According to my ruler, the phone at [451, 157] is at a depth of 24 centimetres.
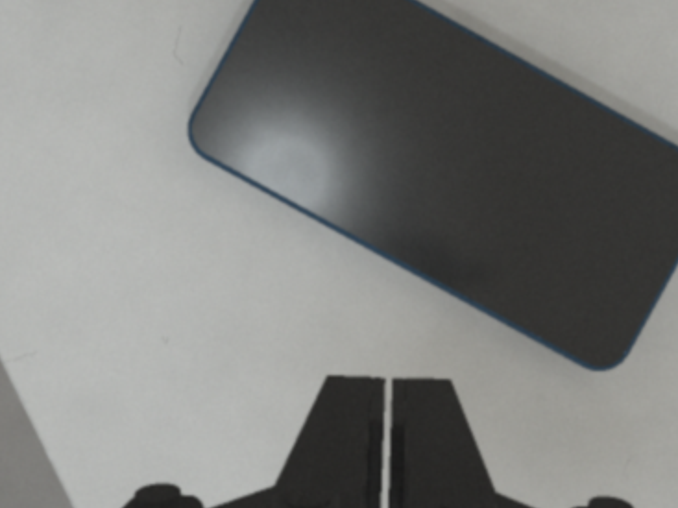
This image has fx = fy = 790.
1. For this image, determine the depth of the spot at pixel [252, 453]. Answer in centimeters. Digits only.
25.9
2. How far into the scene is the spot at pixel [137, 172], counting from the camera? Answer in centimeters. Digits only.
25.4
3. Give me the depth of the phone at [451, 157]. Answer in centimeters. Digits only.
24
